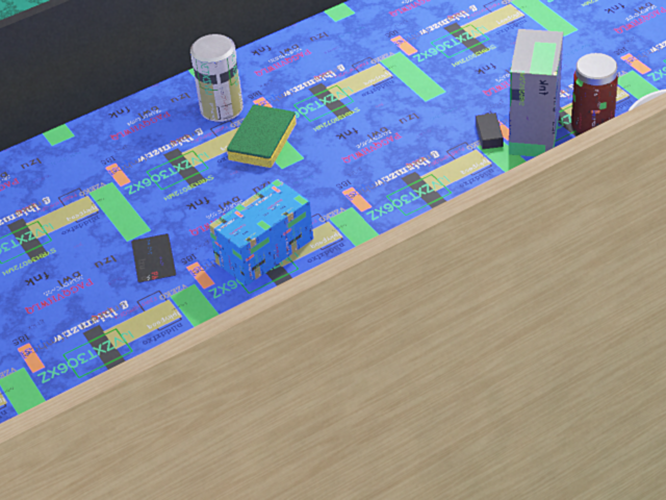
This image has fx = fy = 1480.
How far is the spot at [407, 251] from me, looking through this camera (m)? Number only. 1.44
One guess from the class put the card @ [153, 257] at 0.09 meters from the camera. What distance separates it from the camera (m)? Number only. 2.06
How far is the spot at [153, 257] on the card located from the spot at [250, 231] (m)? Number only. 0.17
